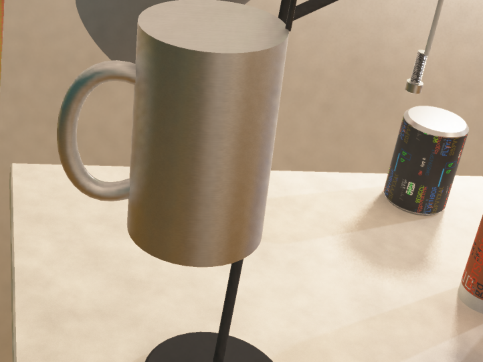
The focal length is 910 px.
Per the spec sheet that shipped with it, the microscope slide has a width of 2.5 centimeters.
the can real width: 7.2 centimeters
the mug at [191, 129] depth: 41 centimeters
